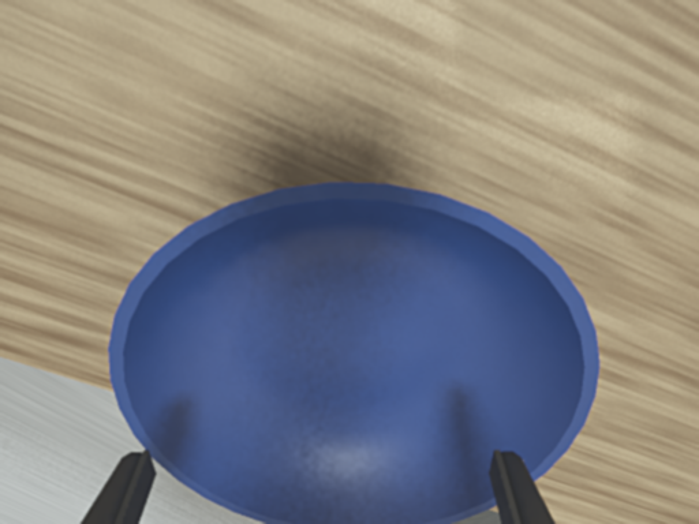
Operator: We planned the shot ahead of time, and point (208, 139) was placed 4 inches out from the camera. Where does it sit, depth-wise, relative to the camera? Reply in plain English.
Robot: The depth is 4 inches.
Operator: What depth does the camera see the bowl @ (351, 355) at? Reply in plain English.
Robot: The depth is 4.9 inches.
